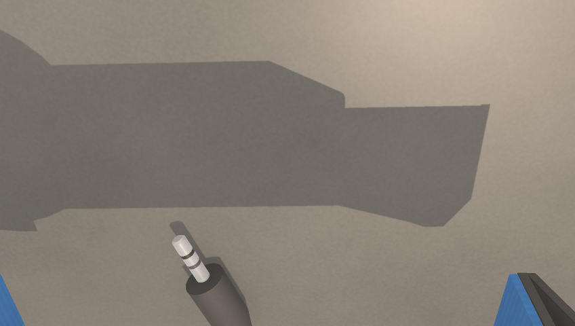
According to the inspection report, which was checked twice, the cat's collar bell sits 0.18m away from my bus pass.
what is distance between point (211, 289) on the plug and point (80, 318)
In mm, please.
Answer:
47 millimeters
